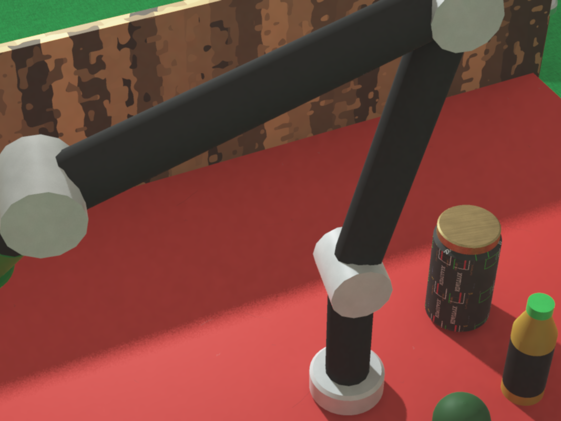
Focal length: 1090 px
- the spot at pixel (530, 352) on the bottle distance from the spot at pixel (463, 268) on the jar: 0.132 meters
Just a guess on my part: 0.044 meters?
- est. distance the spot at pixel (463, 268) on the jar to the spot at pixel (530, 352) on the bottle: 0.132 meters
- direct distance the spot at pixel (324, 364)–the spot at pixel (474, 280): 0.208 meters
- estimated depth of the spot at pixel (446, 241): 1.302 meters
